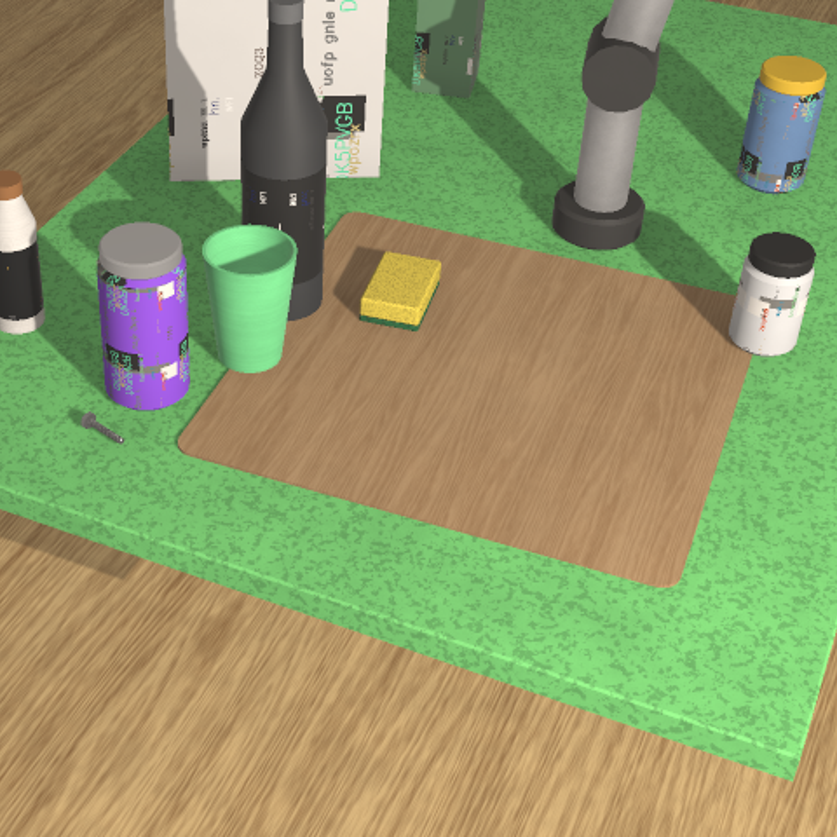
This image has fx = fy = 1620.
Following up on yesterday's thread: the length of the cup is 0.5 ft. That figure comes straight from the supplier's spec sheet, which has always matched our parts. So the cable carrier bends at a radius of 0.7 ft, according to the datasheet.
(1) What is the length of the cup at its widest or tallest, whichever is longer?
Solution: 0.5 ft
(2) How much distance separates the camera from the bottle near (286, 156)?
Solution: ~5.4 ft
